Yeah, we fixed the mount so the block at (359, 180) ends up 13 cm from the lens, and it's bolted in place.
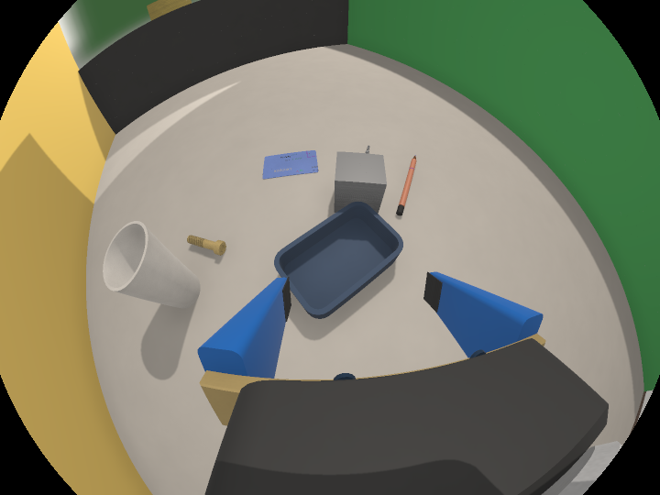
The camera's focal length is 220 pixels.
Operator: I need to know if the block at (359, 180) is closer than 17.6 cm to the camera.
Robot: Yep.
